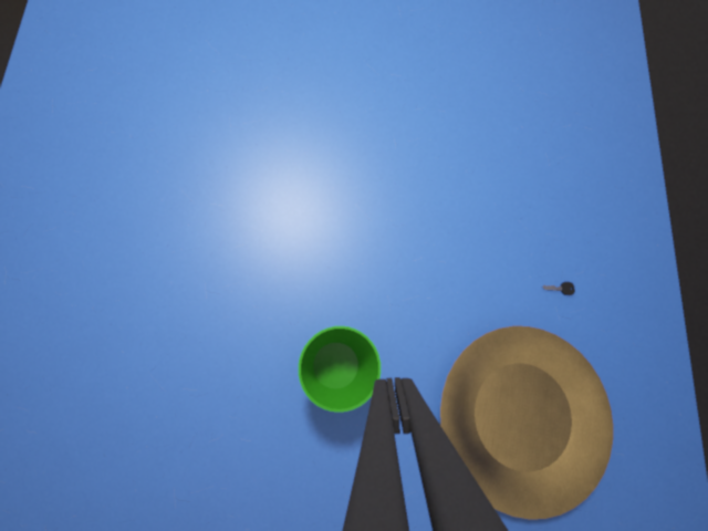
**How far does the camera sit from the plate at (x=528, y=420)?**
About 497 millimeters.

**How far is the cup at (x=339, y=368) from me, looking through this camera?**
About 487 millimeters.

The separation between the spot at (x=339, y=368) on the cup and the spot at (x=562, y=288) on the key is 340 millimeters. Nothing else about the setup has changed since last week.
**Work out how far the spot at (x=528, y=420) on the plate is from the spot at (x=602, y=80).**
About 572 millimeters.

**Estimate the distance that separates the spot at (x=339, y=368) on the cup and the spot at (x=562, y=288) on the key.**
340 millimeters.

